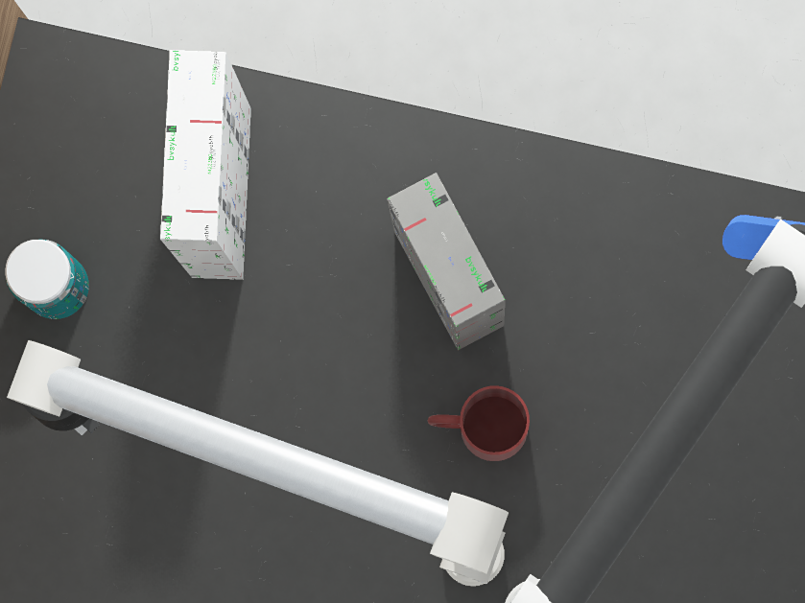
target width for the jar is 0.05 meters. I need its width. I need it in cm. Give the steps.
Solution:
Distance from the camera: about 273.3 cm
Edges: (23, 302), (70, 255)
Span in the image = sqrt((70 - 23)^2 + (302 - 255)^2) = 66 px
Focal length: about 2500 px
True span = distance from the camera * span in the image / focal length = 273.3 * 66 / 2500 = 7.2 cm
